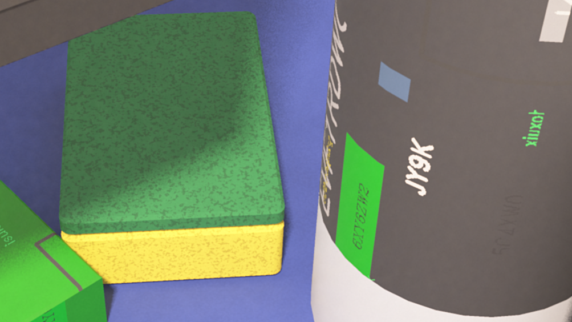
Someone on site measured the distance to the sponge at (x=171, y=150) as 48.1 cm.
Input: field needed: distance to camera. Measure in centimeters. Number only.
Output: 48.1
